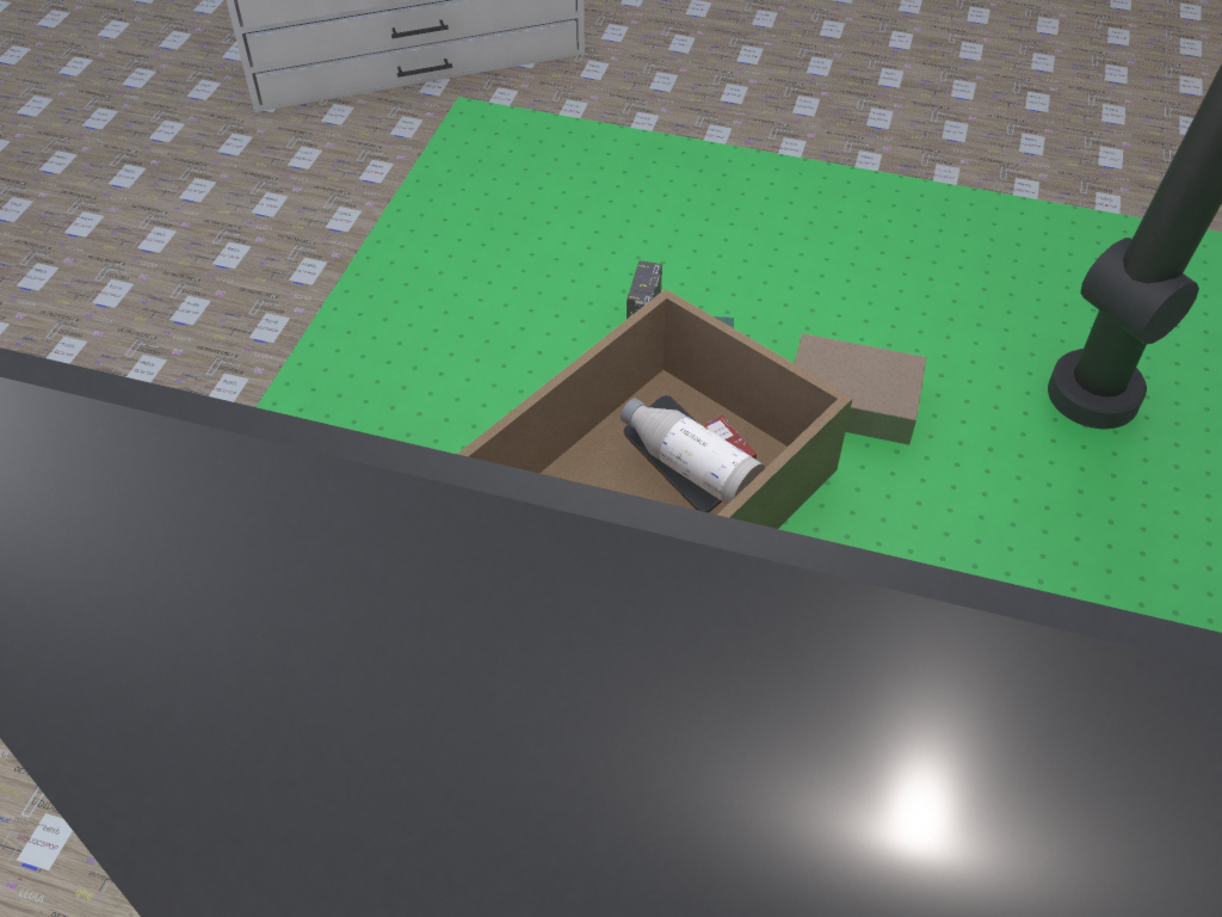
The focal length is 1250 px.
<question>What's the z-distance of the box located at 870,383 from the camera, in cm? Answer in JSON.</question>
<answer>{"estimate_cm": 145}</answer>
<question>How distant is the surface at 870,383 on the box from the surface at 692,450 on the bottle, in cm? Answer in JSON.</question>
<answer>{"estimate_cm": 27}</answer>
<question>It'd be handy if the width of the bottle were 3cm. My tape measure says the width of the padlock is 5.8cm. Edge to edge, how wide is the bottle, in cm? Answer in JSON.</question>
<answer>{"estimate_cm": 5}</answer>
